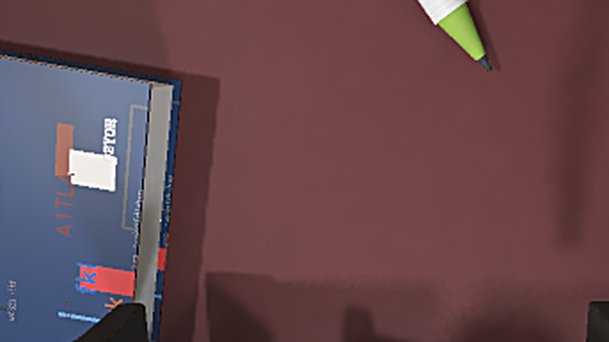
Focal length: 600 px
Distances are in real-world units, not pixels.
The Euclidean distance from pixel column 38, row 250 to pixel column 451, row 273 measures 10.7 cm.
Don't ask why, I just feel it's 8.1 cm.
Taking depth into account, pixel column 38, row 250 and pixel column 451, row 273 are 10.7 cm apart.
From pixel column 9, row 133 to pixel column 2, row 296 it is 4.2 cm.
